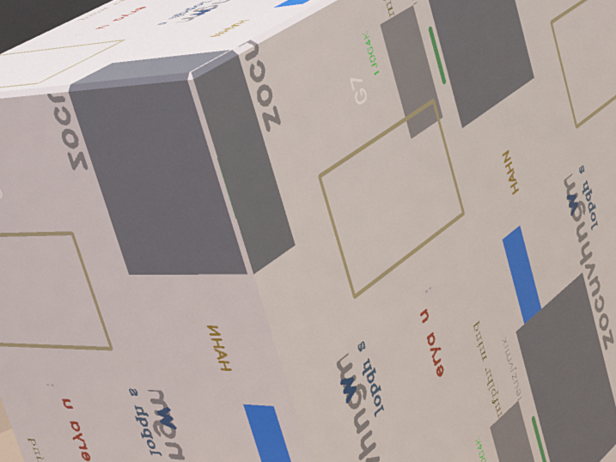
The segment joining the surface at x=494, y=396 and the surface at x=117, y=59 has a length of 8.2 cm.
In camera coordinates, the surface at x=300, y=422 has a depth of 24.7 cm.
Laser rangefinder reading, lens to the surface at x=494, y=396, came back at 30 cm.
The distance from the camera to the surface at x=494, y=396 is 30 cm.
